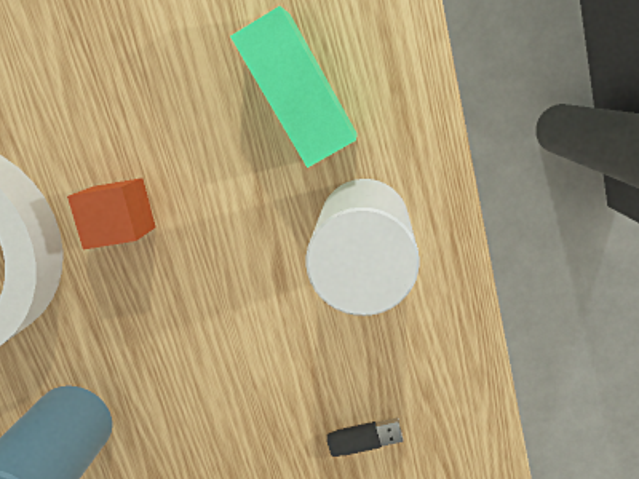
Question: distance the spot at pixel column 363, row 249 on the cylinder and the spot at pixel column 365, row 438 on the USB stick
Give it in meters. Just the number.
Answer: 0.131

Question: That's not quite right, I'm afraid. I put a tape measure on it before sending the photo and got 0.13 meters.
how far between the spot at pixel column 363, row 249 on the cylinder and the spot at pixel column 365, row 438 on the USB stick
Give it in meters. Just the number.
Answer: 0.13

